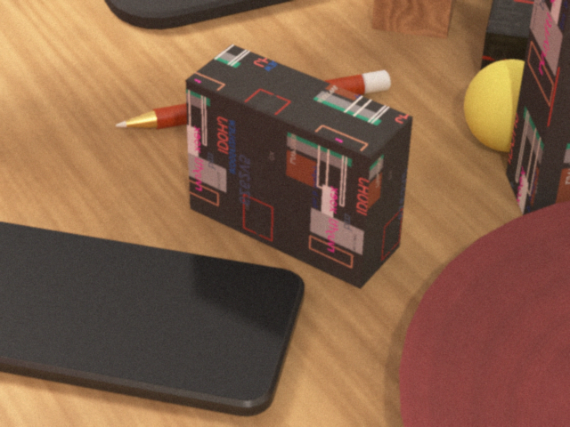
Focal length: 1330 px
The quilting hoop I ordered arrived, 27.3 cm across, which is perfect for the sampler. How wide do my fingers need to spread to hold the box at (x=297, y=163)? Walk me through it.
Depth ≈ 52.0 cm
Edges: (187, 122), (403, 209)
Size in pixels = sqrt((403 - 187)^2 + (209 - 122)^2) = 233 px
Physical size = depth * size in pixels / focal length = 52.0 * 233 / 1330 = 9.1 cm
